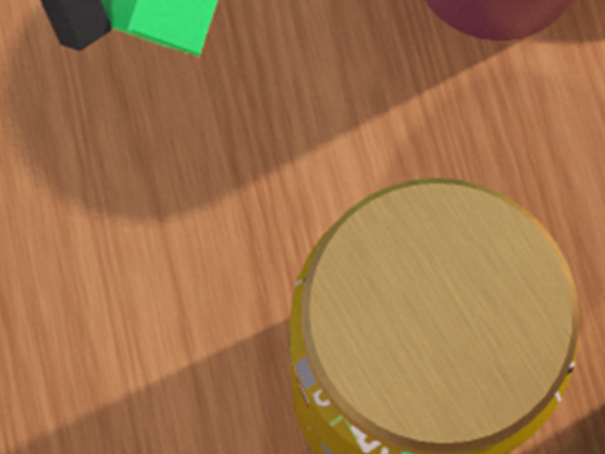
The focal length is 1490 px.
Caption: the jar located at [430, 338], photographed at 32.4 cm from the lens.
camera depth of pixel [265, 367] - 43.8 cm
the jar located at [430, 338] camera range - 32.4 cm
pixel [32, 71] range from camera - 46.1 cm
